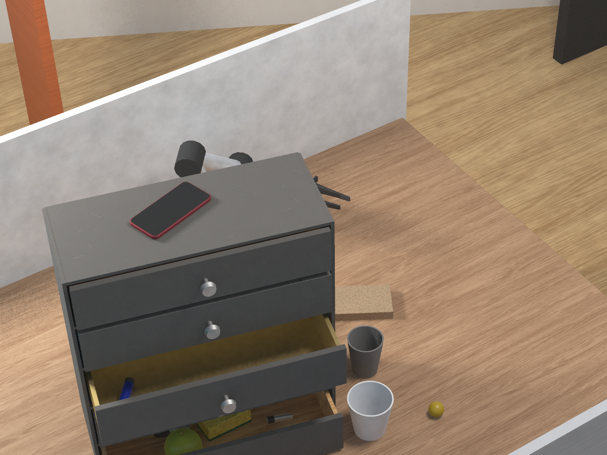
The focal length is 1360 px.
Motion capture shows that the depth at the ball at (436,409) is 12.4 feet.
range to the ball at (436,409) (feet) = 12.4
